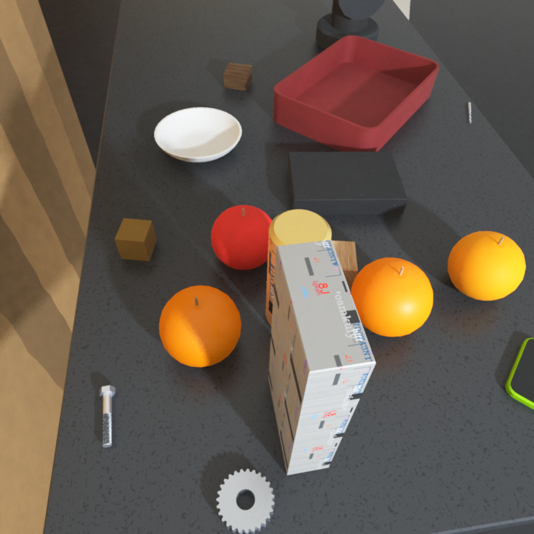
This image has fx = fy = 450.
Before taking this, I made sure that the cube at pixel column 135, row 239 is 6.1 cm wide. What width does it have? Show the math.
Physical span: about 6.1 cm (given)
Answer: 6.1 cm
